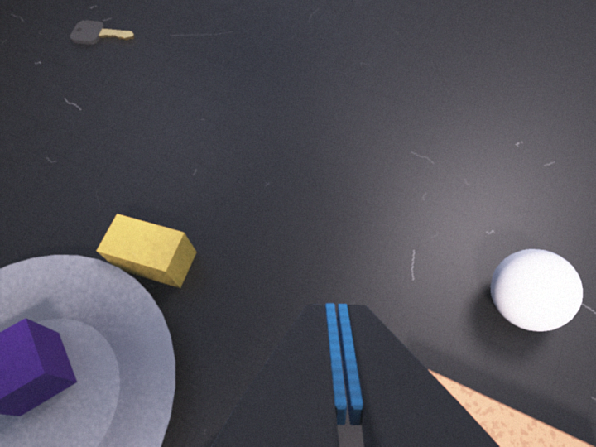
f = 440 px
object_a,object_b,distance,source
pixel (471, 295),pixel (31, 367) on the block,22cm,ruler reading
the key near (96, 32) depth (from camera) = 35cm.
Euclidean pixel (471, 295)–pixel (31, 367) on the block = 22cm.
